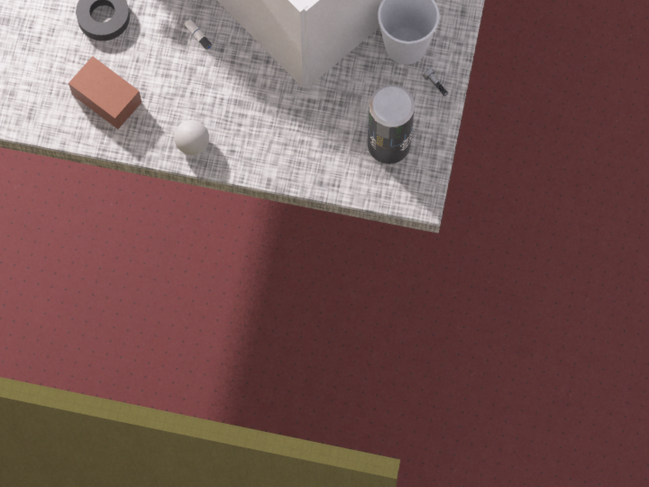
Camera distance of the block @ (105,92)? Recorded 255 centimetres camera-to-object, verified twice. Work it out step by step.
Distance from the camera: about 255.0 cm (as stated)
There's nothing to calculate: the depth is 255.0 cm.
